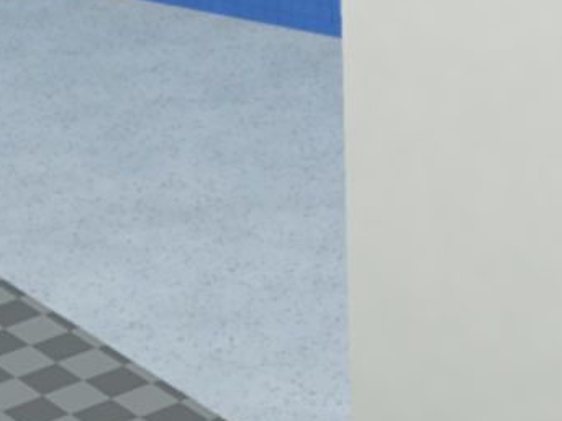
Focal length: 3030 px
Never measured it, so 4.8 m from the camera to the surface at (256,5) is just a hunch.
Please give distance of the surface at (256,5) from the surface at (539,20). 2.5 m.
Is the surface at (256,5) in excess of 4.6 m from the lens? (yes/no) No.
